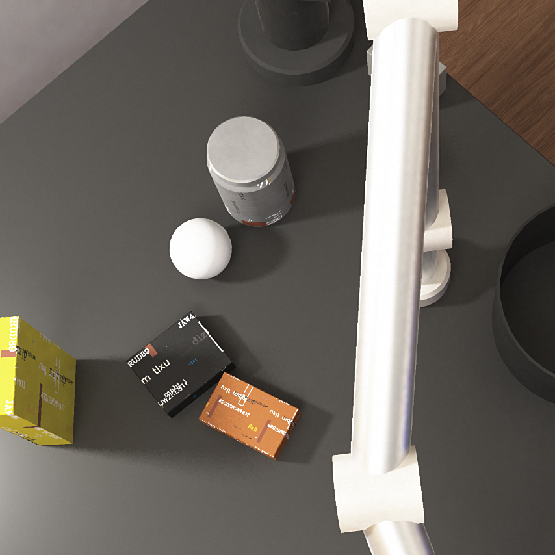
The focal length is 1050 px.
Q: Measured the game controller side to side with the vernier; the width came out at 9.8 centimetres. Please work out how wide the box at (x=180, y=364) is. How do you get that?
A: Depth ≈ 111.2 cm
Endpoints: (148, 390), (213, 338)
Size in the image = √((213 - 148)² + (390 - 338)²) = 83 px
Real size = depth × size in the image / focal length = 111.2 × 83 / 1050 = 8.8 cm
